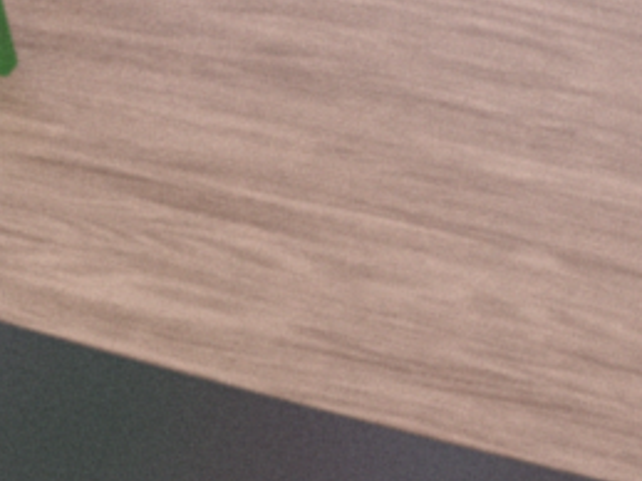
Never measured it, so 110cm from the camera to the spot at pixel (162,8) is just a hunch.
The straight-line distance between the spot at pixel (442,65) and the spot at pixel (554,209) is 35.1cm.
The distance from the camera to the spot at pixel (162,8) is 157.8cm.
